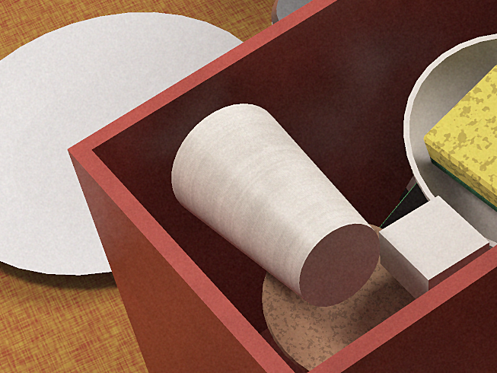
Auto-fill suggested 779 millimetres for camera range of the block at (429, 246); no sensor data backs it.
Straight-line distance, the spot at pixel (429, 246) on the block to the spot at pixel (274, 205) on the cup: 81 millimetres.
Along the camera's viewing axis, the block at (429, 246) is 778 millimetres out.
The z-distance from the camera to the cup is 763 millimetres.
